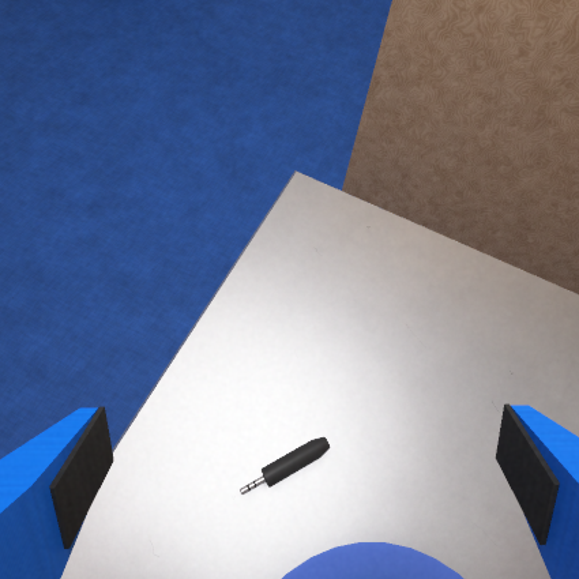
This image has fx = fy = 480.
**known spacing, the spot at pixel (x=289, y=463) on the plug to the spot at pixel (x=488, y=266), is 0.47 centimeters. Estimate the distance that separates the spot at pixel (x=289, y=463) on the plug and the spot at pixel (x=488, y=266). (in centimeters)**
That 0.47 centimeters doesn't fit this picture. I'd estimate 19.2 centimeters.

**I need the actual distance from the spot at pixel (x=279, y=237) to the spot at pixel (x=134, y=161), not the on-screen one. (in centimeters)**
Straight line: 97.5 centimeters.

